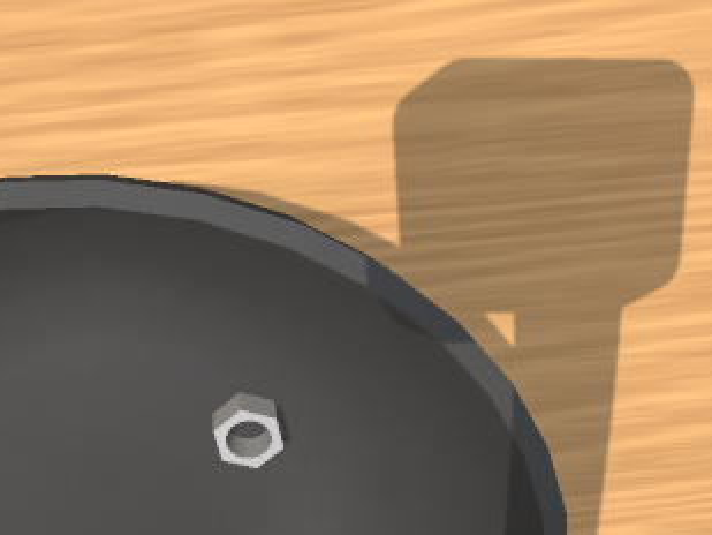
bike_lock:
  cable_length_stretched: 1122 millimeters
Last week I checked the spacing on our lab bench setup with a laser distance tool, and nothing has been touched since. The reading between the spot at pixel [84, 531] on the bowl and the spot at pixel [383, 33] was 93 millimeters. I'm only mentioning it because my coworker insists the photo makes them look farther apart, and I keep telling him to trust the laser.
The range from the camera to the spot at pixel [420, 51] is 148 millimeters.
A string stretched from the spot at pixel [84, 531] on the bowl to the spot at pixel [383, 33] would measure 93 millimeters.
